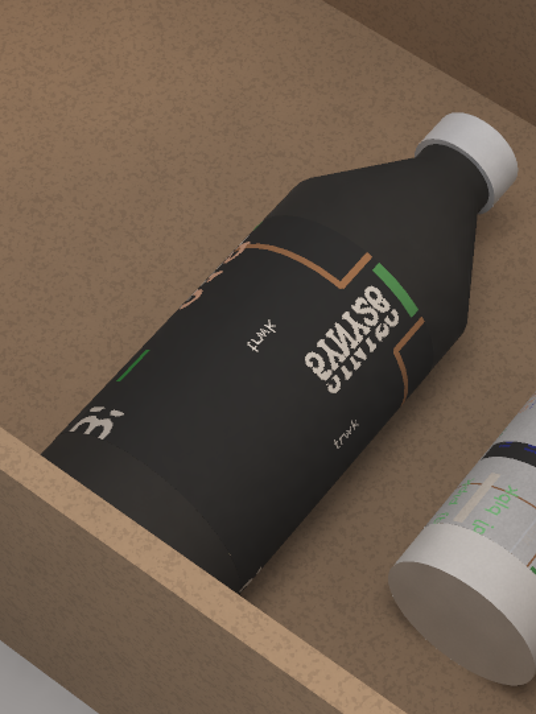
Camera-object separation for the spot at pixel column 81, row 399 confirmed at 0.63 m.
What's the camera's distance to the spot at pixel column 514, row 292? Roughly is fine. 0.65 m
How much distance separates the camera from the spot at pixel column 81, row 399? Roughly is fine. 0.63 m
